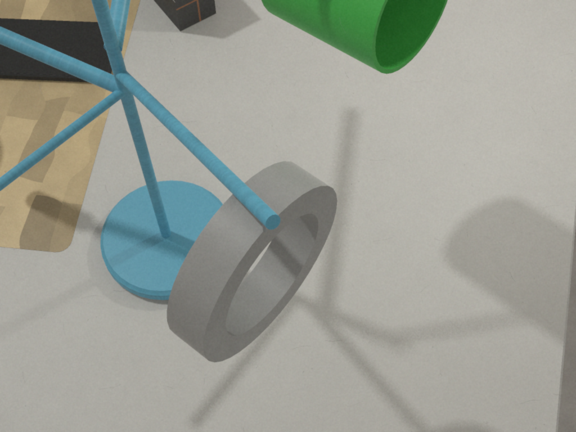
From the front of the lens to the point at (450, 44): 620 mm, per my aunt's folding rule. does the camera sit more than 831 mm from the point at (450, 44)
No.
